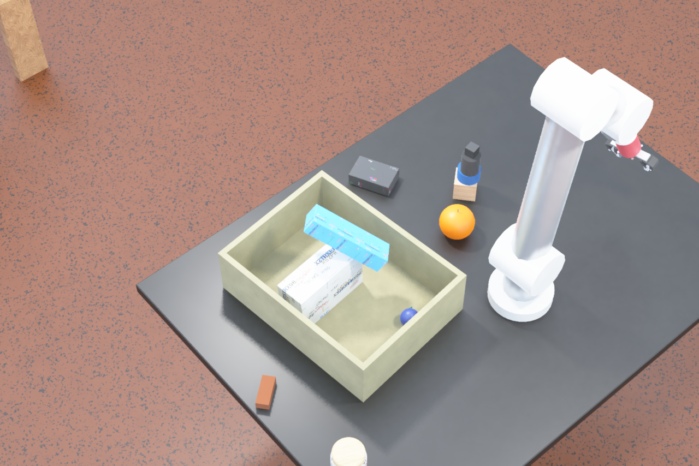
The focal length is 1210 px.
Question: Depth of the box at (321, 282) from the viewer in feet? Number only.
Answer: 7.9

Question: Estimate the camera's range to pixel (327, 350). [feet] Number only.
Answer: 7.6

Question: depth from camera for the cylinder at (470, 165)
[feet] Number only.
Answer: 8.4

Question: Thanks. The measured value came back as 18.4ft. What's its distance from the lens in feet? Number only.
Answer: 18.4

